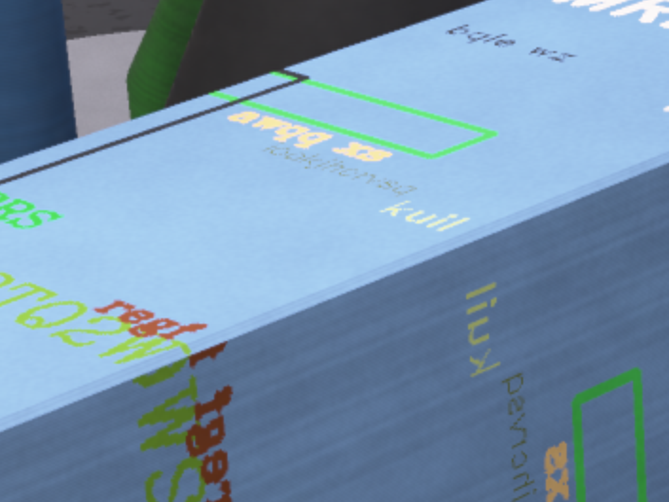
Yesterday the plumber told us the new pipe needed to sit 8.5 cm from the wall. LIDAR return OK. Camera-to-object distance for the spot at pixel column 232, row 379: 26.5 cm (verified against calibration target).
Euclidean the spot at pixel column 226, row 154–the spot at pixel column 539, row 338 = 4 cm
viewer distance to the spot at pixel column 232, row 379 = 26.5 cm
